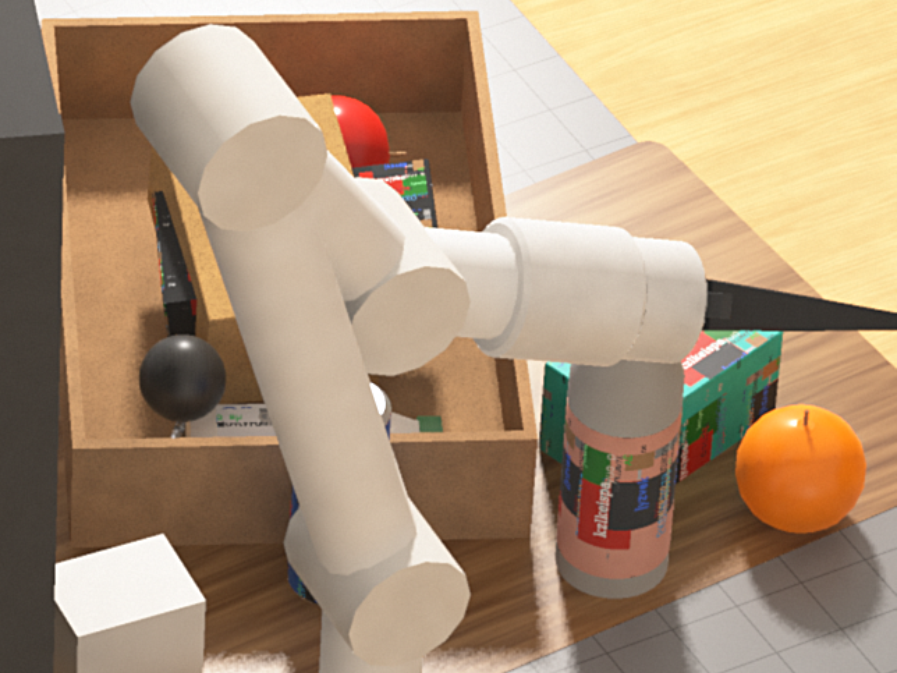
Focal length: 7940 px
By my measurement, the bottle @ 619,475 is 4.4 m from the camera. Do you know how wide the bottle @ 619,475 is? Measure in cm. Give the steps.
Distance from the camera ≈ 440.0 cm (your figure)
Endpoints: (562, 472), (674, 482)
Size in the image = √((674 - 562)² + (482 - 472)²) = 112 px
True size = distance from the camera · size in the image / focal length = 440.0 · 112 / 7940 = 6.2 cm
